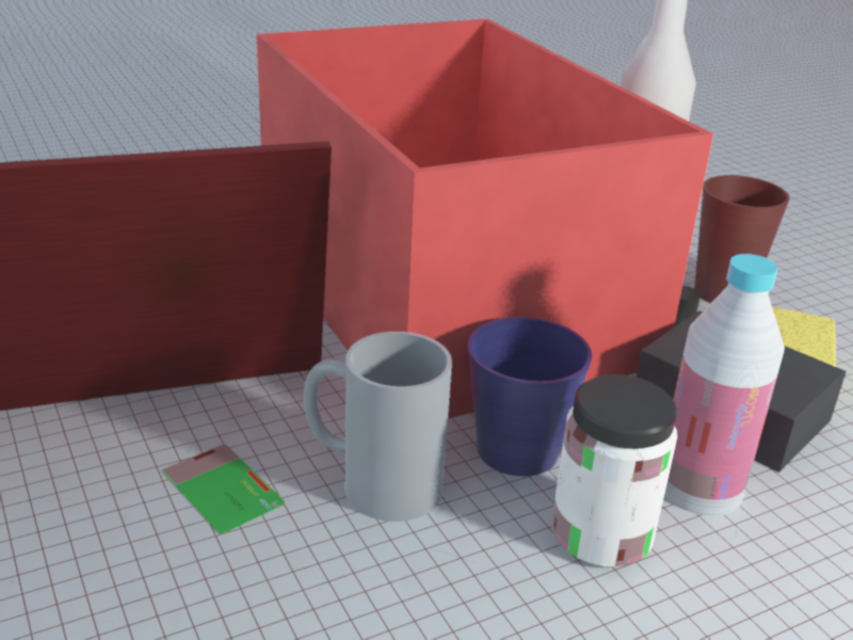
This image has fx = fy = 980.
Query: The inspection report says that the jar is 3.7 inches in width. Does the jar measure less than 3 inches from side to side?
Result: no
